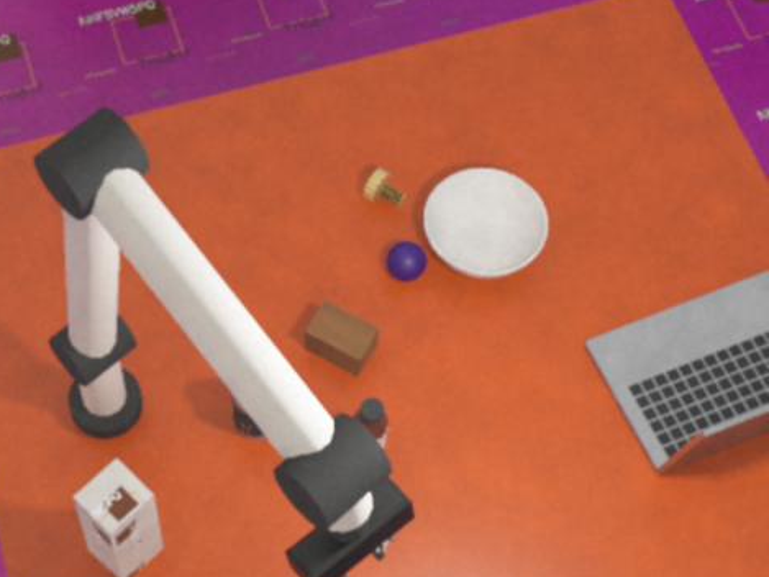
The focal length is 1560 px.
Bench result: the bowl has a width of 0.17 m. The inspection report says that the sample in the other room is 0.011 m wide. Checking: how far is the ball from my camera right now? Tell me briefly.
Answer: 2.17 m.
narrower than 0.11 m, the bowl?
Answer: no
